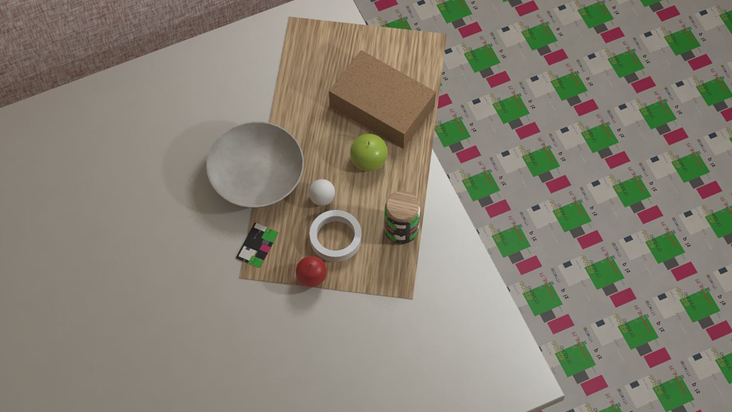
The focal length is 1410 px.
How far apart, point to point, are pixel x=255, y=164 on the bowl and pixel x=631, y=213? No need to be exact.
Around 1.2 m.

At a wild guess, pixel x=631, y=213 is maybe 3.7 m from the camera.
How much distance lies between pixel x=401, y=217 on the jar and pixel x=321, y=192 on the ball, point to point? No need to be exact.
Around 0.2 m.

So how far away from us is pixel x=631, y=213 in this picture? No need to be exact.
Around 3.6 m.

